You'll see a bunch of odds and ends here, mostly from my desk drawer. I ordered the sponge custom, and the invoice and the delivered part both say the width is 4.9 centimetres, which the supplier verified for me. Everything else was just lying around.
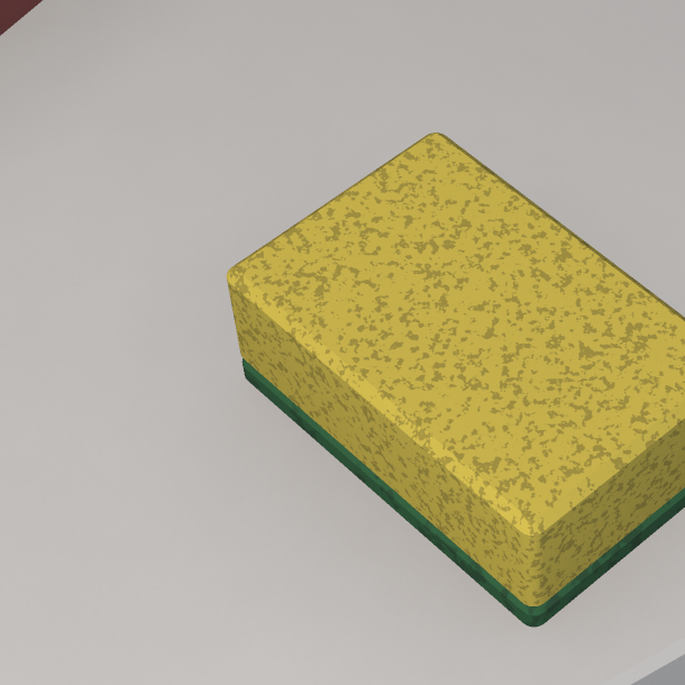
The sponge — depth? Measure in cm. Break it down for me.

Physical size = 4.9 cm (given)
Endpoints: (372, 491), (589, 244)
Apparent size = sqrt((589 - 372)^2 + (491 - 244)^2) = 329 px
Focal length ≈ 2230 px
Depth = focal length * physical size / apparent size = 2230 * 4.9 / 329 = 33.2 cm
